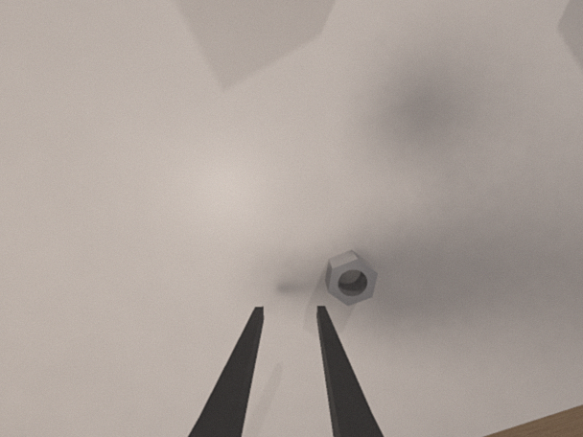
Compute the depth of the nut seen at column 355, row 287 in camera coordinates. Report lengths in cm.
13.1
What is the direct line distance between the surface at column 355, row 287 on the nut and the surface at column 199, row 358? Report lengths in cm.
11.7
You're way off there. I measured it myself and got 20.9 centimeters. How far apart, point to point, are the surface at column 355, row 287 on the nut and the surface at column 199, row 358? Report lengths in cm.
20.9
